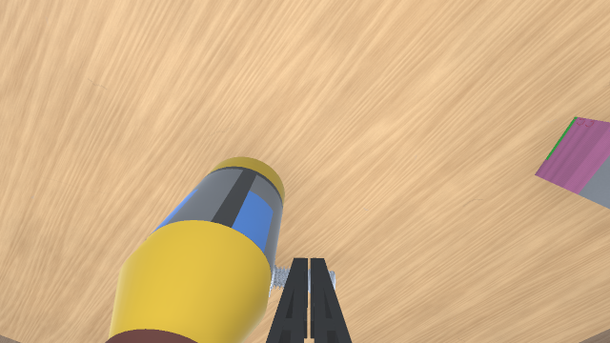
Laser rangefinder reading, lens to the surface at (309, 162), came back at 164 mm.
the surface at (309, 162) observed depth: 164 mm
